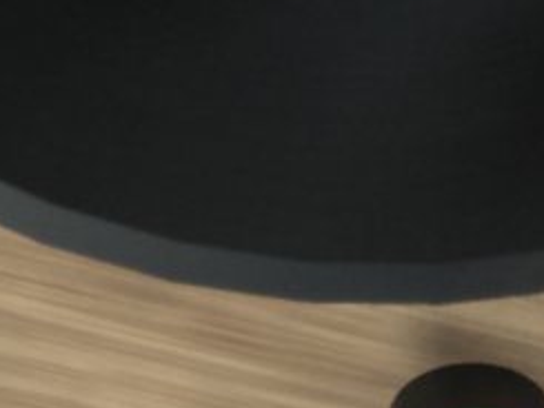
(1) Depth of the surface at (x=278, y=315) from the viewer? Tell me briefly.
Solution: It's 17.8 cm away.
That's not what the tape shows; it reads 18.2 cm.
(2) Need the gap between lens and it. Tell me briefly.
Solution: It's 18.2 cm.
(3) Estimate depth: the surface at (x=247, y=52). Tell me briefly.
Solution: 6.4 cm.
